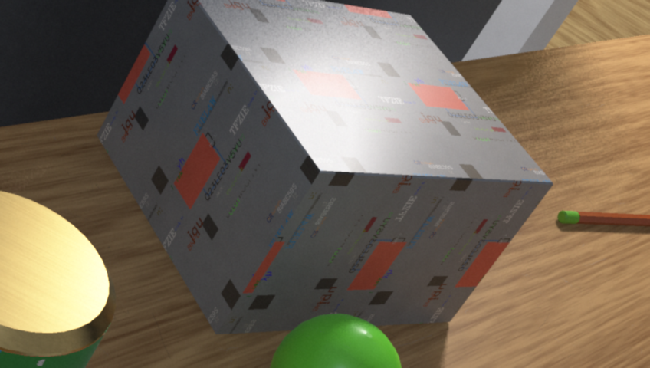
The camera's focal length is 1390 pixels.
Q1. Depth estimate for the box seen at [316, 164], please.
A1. Roughly 571 mm from the viewpoint.

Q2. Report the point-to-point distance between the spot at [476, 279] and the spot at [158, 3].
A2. Somewhere around 394 mm.

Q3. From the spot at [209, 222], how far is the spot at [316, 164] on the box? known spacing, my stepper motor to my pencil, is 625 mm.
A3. 74 mm

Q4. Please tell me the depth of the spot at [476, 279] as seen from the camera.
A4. Maybe 701 mm.

